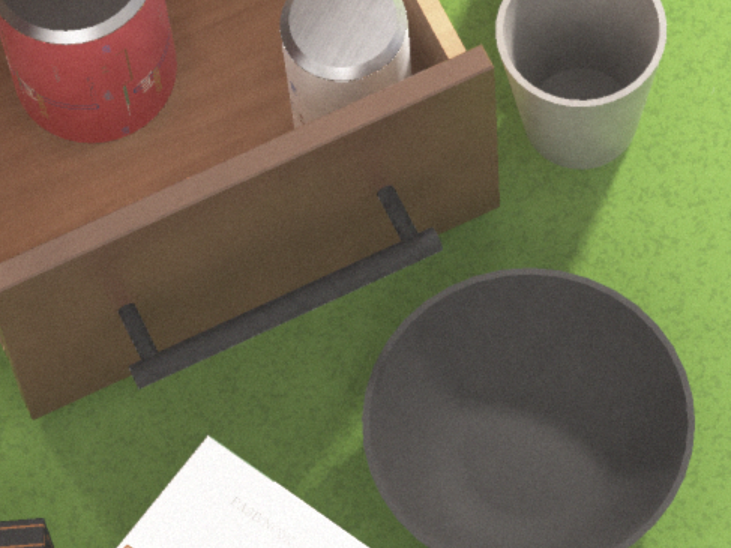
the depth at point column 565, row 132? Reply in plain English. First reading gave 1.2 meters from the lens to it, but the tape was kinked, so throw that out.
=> The camera sees point column 565, row 132 at a depth of 1.79 meters.
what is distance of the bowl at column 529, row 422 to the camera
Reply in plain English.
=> In camera coordinates, the bowl at column 529, row 422 has a depth of 1.78 meters.
